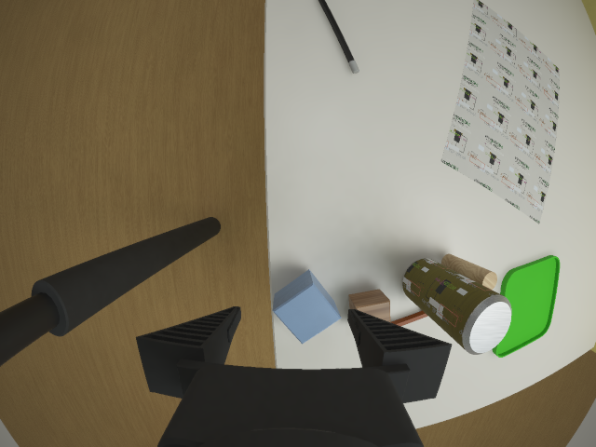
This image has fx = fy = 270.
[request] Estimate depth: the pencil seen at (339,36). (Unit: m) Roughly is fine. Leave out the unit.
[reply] 0.25
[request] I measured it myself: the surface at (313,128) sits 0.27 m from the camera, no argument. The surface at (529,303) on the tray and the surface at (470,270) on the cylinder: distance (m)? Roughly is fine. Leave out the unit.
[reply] 0.21
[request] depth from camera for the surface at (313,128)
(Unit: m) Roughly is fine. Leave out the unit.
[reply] 0.27
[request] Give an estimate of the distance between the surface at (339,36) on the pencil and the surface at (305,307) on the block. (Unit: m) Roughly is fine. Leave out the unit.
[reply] 0.29
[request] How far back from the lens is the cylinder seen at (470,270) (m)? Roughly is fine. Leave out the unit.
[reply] 0.23
